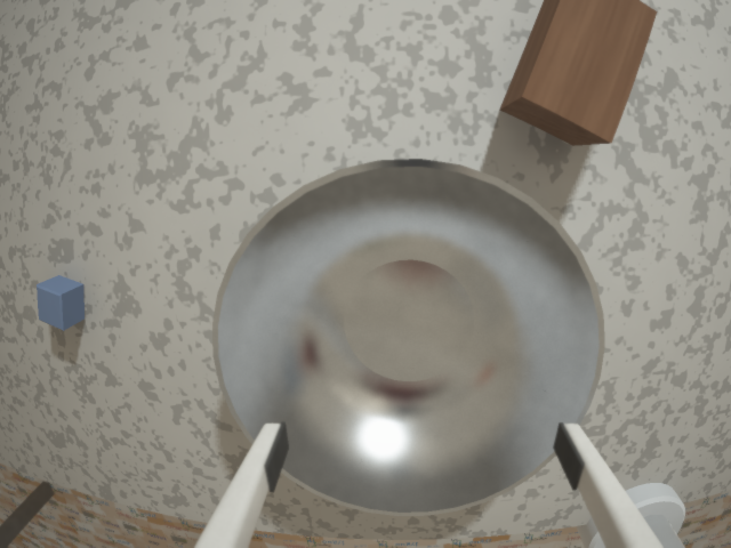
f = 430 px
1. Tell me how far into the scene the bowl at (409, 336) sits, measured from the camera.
About 23.9 centimetres
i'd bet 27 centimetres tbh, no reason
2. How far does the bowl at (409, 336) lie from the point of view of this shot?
About 23.9 centimetres
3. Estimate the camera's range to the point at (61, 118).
About 23.2 centimetres
